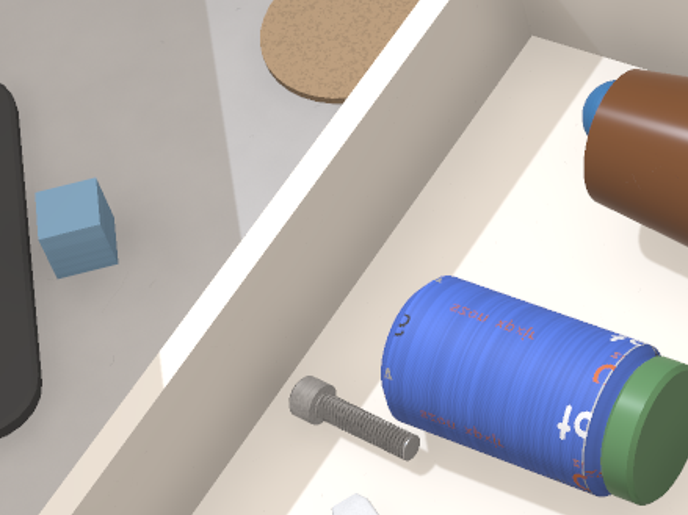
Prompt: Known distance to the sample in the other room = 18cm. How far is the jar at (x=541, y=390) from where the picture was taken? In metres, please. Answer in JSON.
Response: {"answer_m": 1.24}

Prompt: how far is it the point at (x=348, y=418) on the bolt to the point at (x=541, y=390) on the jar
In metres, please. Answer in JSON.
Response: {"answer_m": 0.11}

